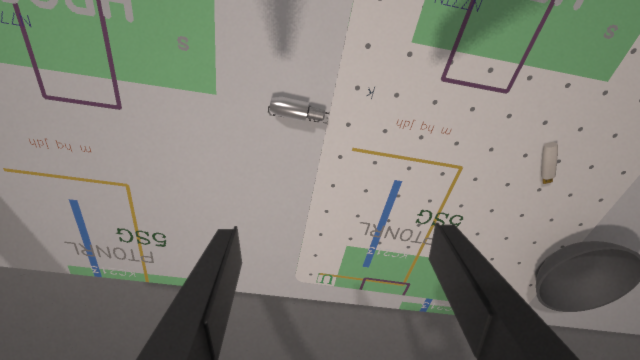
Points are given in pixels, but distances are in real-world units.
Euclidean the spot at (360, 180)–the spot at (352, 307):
136.9 centimetres
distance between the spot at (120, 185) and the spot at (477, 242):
35.1 centimetres
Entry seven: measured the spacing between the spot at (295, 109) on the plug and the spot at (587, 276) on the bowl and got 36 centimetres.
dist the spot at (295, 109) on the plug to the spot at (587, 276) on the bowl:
36 centimetres
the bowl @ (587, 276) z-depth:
36.3 centimetres
